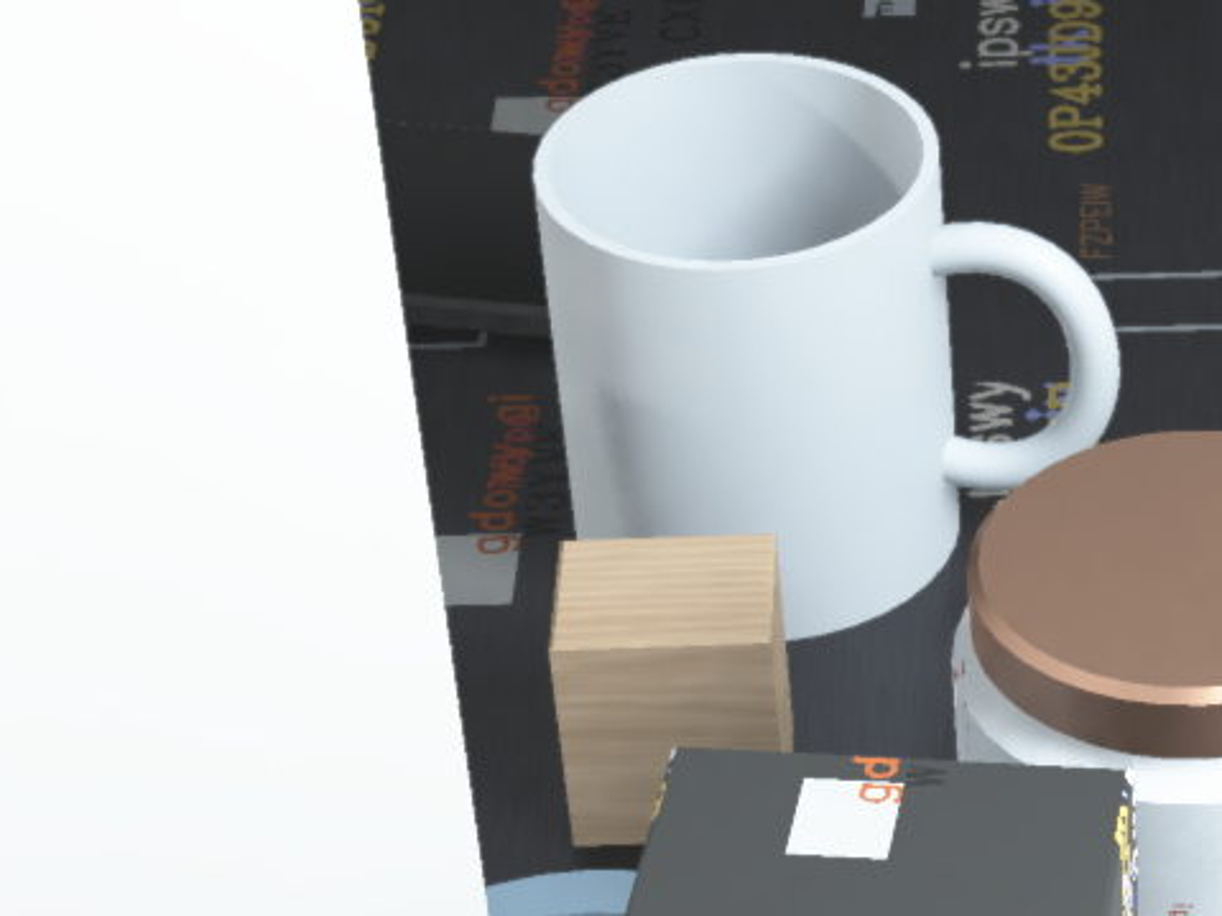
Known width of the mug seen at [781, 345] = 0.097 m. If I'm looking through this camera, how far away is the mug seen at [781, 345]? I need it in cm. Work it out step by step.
True size = 9.7 cm (as stated)
Edges: (556, 371), (1103, 305)
Size in the image = √((1103 − 556)² + (371 − 305)²) = 551 px
Focal length ≈ 4860 px
Depth = focal length × true size ÷ size in the image = 4860 × 9.7 ÷ 551 = 85.6 cm
